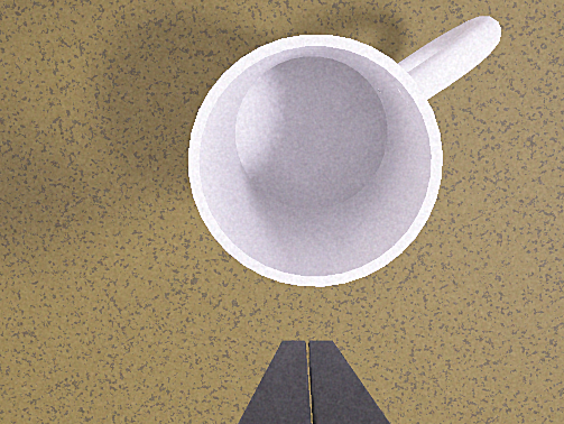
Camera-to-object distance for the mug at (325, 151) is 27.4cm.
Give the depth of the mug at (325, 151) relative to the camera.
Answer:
27.4cm.
